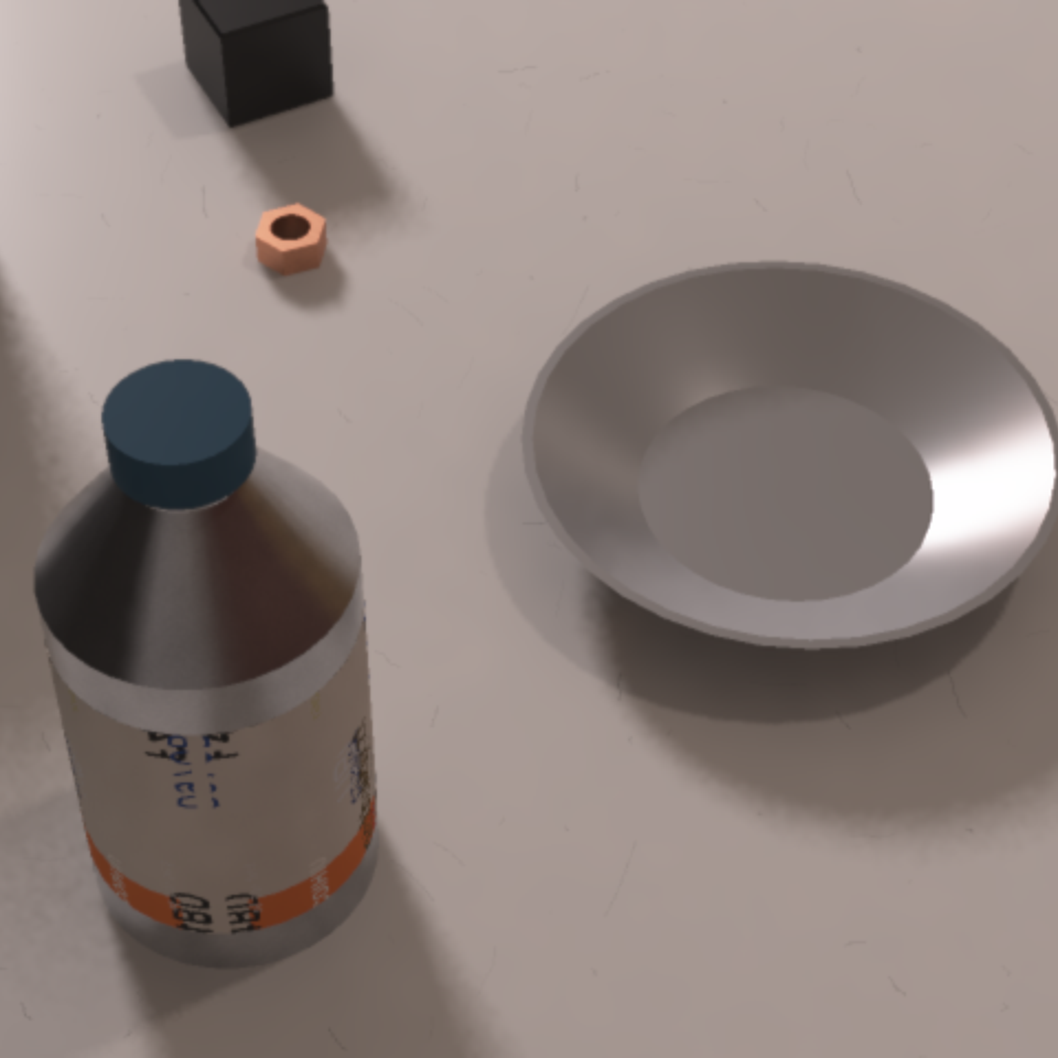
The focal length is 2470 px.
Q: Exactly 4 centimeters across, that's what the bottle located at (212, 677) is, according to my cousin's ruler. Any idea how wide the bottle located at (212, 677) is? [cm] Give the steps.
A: Physical span = 4.0 cm (as stated)
There's nothing to calculate: the width is 4.0 cm.
